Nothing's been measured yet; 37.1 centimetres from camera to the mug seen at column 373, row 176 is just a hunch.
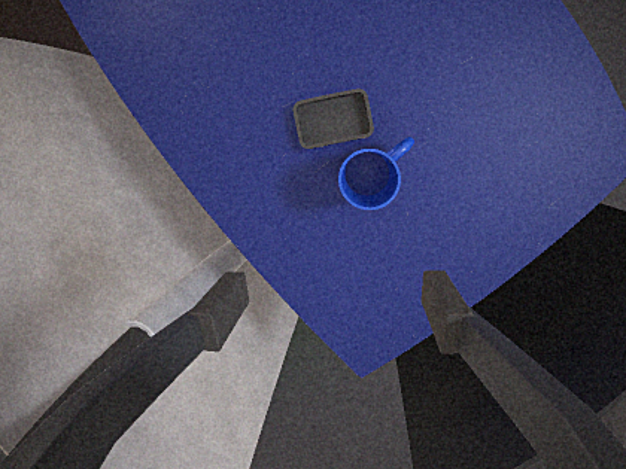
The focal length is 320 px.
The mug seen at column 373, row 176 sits 42.4 centimetres from the camera.
